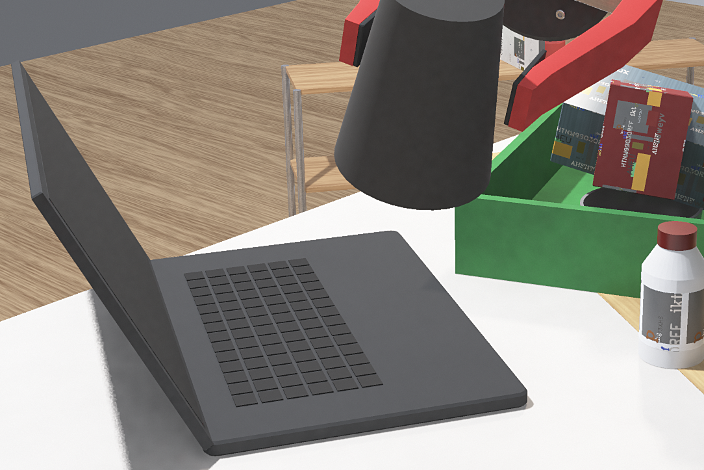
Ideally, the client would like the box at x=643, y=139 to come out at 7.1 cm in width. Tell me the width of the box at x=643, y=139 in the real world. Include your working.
Depth ≈ 127.0 cm
Edge pixels: (602, 131), (684, 146)
Span in the image = √((684 - 602)² + (146 - 131)²) = 83 px
Focal length ≈ 1440 px
True span = depth · span in the image / focal length = 127.0 · 83 / 1440 = 7.3 cm
